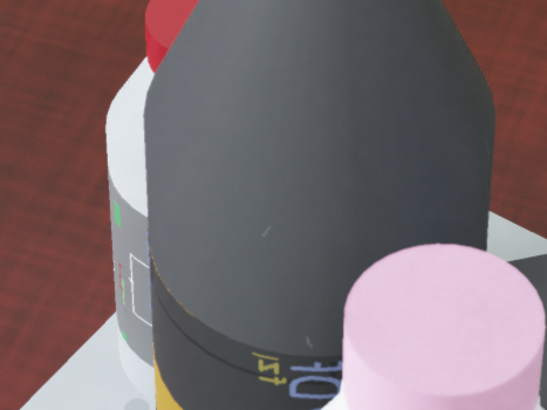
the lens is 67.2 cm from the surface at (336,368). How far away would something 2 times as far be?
134.4 cm
